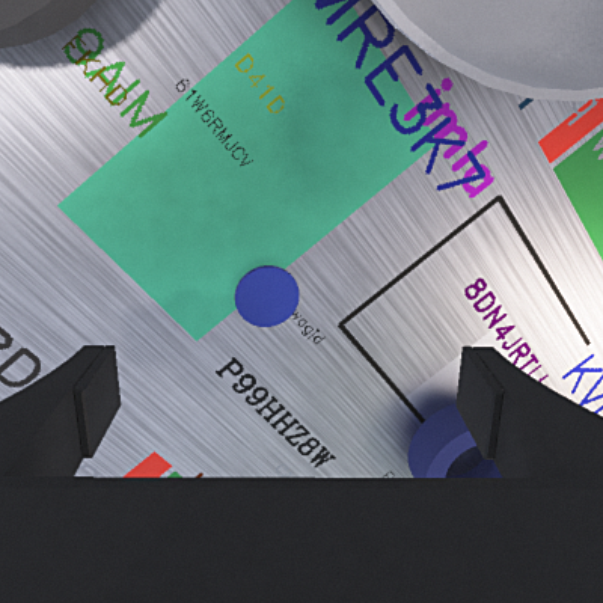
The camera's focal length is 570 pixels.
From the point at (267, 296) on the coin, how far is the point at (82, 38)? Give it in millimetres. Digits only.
105

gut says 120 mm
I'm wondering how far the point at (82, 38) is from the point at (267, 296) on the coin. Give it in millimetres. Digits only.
105

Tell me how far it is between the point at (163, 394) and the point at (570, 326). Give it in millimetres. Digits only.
177

